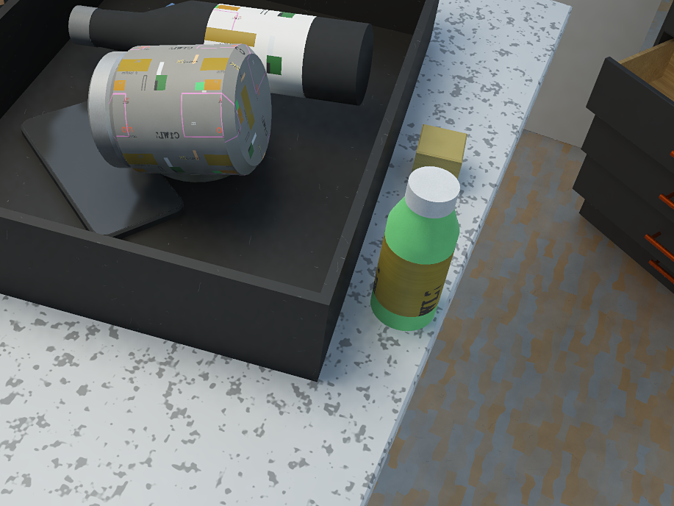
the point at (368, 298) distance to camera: 22.5 inches
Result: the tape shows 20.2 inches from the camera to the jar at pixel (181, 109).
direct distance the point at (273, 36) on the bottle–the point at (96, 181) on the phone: 6.4 inches
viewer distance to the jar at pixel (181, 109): 20.2 inches
